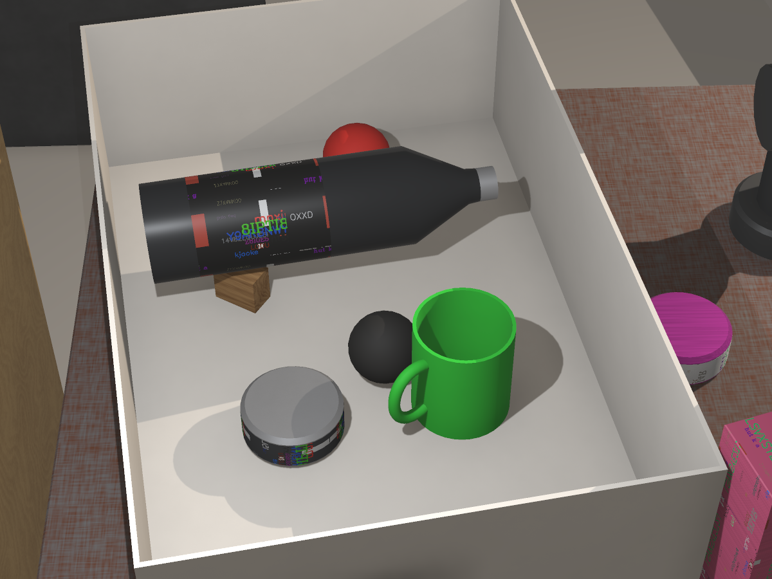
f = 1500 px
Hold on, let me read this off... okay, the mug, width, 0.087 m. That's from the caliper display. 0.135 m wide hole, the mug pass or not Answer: yes
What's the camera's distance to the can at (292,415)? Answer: ~1.22 m
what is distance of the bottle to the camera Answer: ~1.28 m
